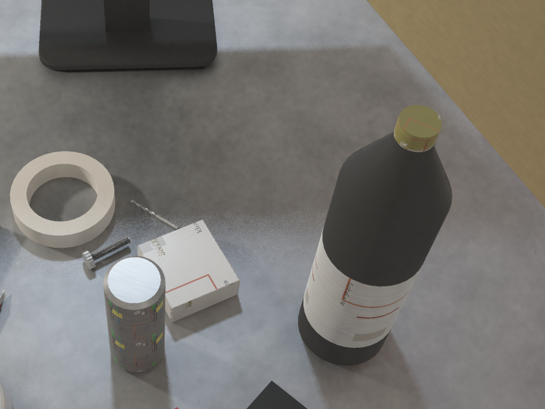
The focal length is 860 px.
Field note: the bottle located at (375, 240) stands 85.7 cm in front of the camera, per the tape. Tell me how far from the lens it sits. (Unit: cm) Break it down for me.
Depth: about 85.7 cm (your figure)
Answer: 85.7 cm
